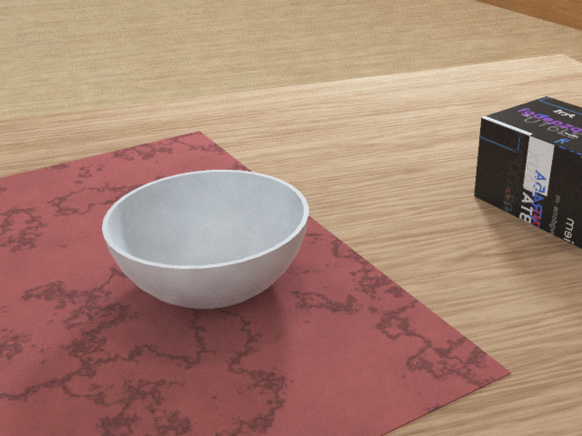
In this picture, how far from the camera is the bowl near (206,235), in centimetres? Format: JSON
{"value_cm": 51.7}

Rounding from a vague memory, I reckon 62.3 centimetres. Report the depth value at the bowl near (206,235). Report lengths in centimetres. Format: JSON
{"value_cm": 51.7}

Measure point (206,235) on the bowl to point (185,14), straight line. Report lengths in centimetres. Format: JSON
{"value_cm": 361.1}

